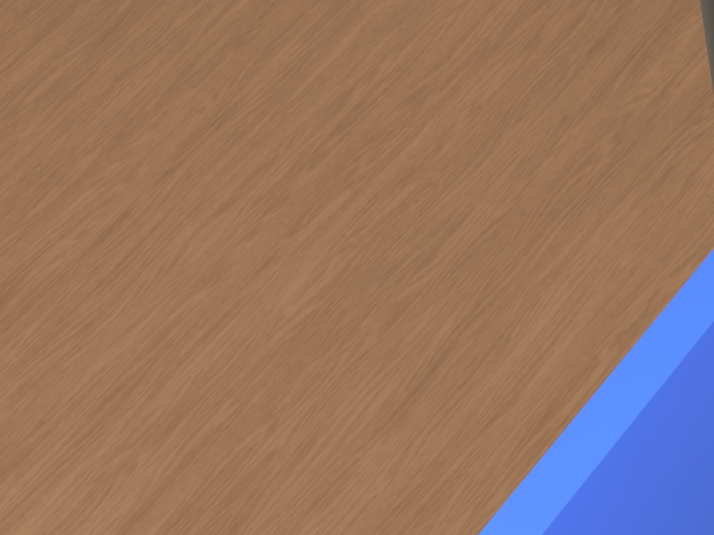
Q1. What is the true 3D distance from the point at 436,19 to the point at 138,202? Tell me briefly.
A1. Around 0.37 metres.

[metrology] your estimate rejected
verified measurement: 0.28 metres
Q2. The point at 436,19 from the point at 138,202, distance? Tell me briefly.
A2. Straight line: 0.28 metres.

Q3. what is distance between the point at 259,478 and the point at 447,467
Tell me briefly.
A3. I get 0.11 metres.

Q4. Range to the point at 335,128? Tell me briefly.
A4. Depth: 2.39 metres.

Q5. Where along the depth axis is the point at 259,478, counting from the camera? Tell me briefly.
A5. 2.13 metres.

